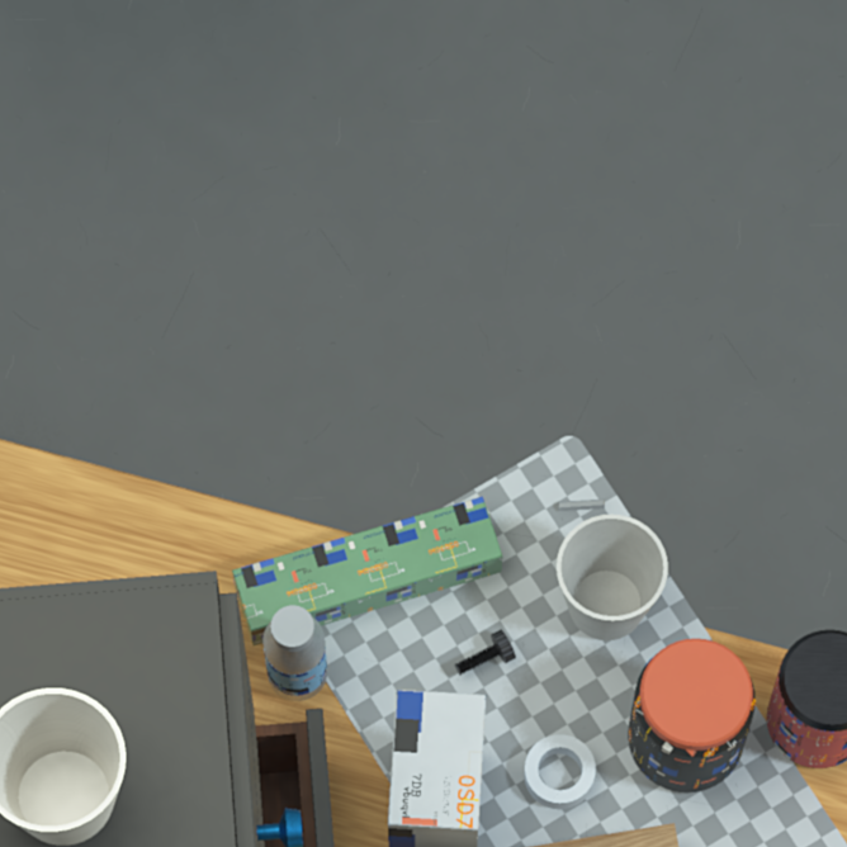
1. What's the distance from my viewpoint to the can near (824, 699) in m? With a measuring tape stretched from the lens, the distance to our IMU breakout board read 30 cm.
2.82 m
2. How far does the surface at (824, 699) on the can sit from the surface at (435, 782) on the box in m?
0.28 m
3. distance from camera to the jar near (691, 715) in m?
2.8 m
